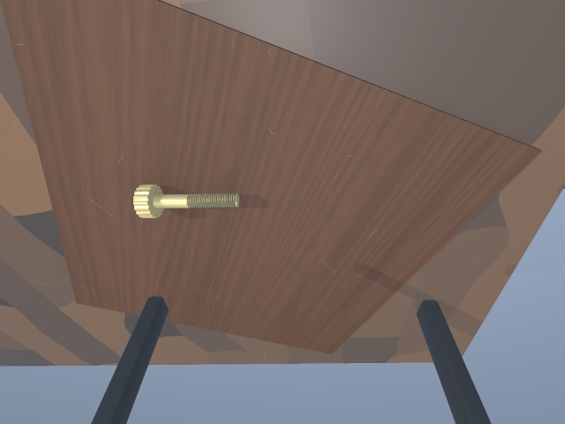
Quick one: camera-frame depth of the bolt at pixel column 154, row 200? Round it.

Close to 16 cm.

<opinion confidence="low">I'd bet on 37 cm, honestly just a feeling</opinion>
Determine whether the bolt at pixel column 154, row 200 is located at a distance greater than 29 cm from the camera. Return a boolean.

False

